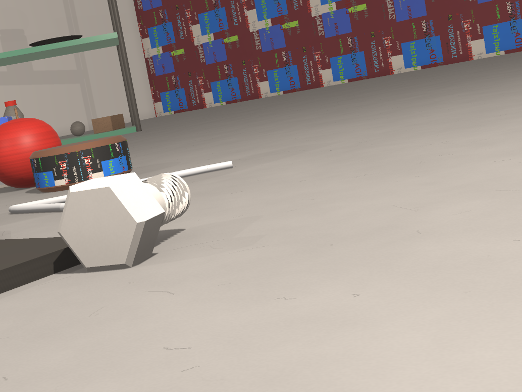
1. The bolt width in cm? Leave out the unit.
3.2
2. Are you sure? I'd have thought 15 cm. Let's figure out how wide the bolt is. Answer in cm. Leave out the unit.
3.2
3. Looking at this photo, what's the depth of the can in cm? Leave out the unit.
63.4
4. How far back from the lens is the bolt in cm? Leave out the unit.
26.6
